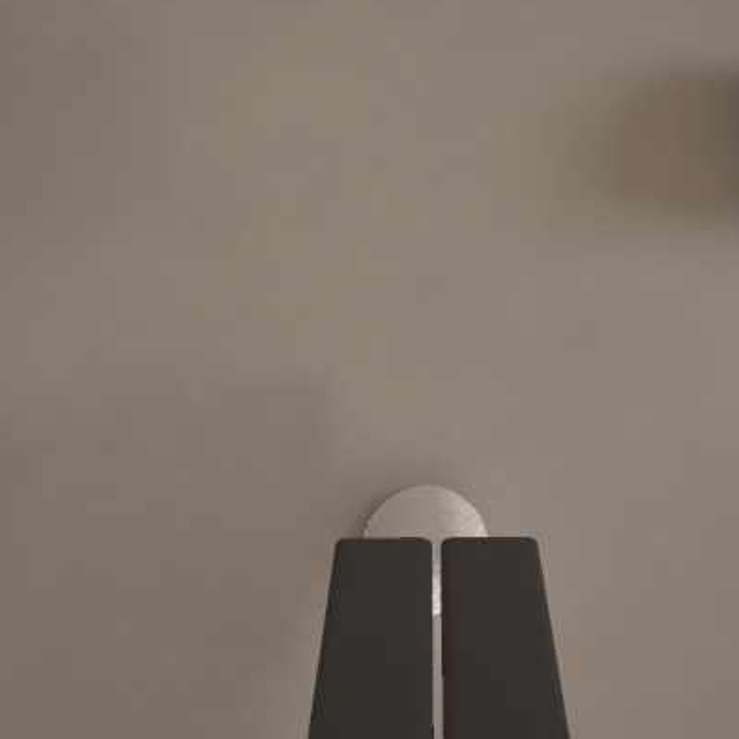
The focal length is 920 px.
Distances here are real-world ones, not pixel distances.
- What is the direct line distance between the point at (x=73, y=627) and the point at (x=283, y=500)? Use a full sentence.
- From the point at (x=73, y=627) to the point at (x=283, y=500) it is 4 centimeters.
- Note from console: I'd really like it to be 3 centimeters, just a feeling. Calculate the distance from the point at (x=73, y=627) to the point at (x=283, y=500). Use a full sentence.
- A straight line from the point at (x=73, y=627) to the point at (x=283, y=500) would be 4 centimeters long.
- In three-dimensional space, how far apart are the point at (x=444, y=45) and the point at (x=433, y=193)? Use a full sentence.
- Measured point to point, the point at (x=444, y=45) and the point at (x=433, y=193) are 3 centimeters apart.
